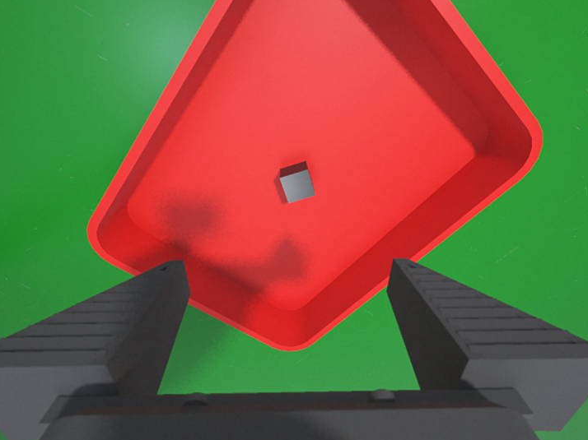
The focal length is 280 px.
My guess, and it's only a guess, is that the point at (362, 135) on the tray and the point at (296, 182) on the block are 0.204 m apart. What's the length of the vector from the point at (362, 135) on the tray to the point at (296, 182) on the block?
About 0.065 m.
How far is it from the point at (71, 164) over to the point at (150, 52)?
About 0.115 m.
